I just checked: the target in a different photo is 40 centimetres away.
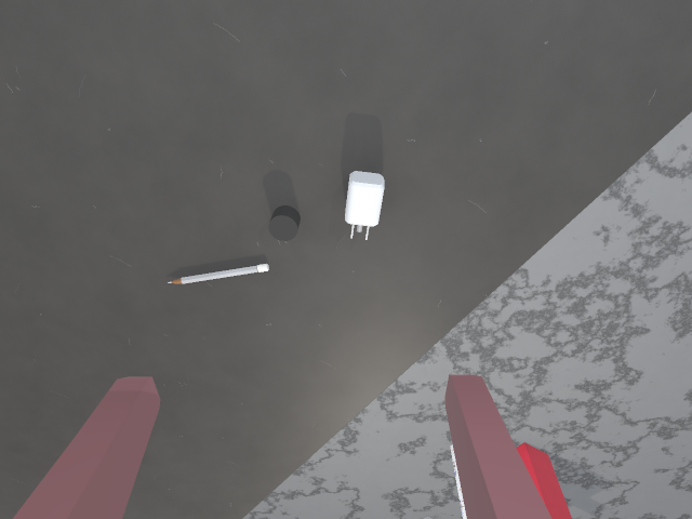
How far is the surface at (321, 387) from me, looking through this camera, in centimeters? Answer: Around 52 centimetres
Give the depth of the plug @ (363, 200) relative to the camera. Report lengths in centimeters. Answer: Around 35 centimetres
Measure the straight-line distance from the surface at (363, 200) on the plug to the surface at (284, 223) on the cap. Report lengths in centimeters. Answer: Around 7 centimetres
